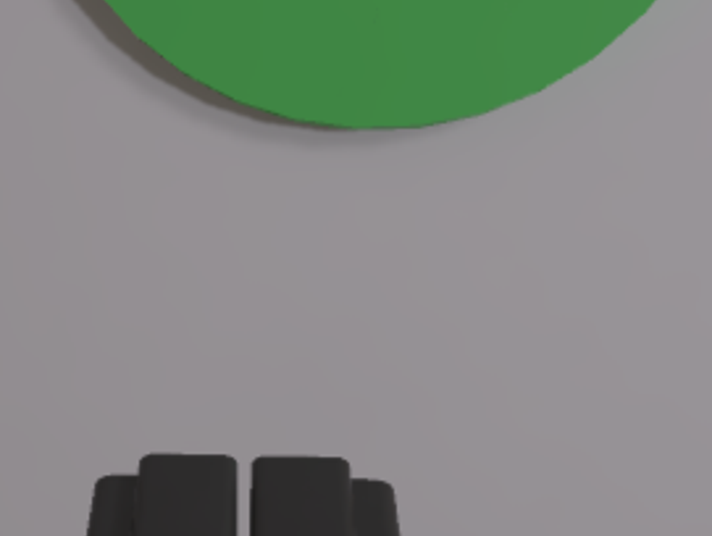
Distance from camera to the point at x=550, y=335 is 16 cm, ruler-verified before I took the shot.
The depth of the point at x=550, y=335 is 16 cm.
